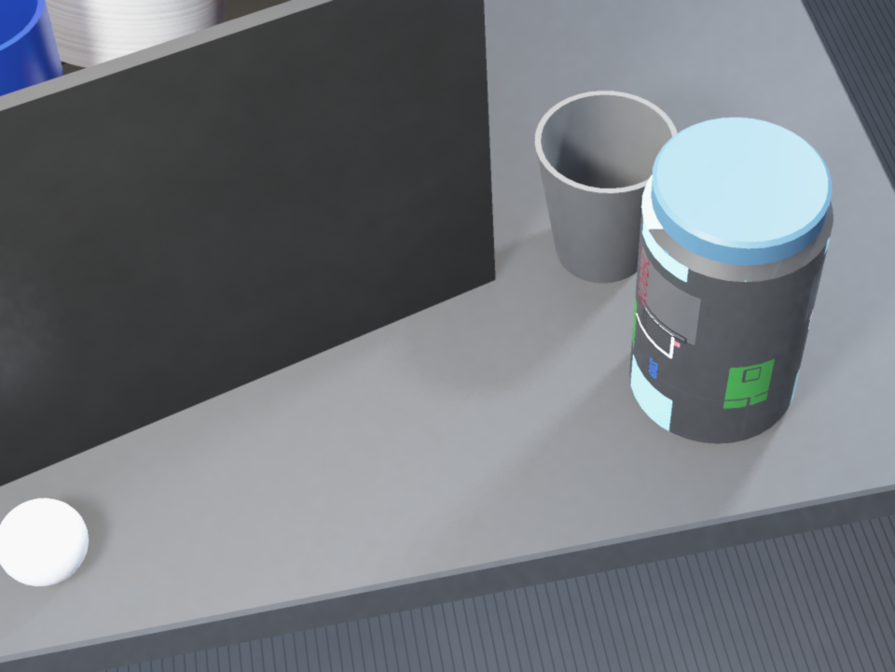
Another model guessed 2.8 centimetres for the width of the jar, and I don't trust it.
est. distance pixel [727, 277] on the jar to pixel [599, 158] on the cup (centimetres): 19.2
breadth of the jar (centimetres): 8.3
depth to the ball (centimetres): 65.4
